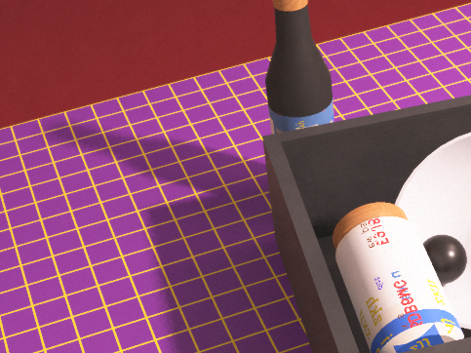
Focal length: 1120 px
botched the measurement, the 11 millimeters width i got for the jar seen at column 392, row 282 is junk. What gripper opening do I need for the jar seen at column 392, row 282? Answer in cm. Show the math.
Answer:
Depth ≈ 81.9 cm
Edges: (349, 295), (431, 265)
Size in pixels = √((431 - 349)² + (295 - 265)²) = 87 px
Actual size = depth · size in pixels / focal length = 81.9 · 87 / 1120 = 6.4 cm
